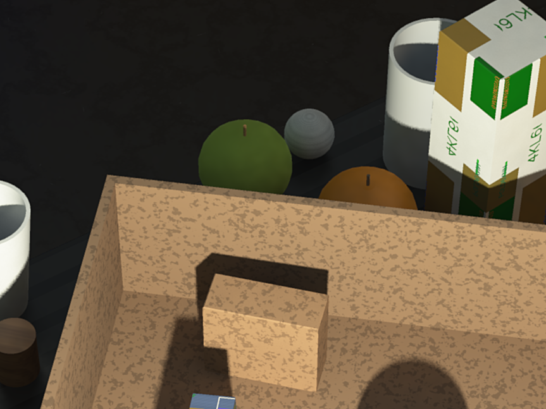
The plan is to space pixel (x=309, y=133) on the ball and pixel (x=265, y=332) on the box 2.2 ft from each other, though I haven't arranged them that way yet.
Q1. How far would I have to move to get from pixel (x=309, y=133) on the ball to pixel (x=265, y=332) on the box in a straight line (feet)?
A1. They're about 0.7 ft apart.

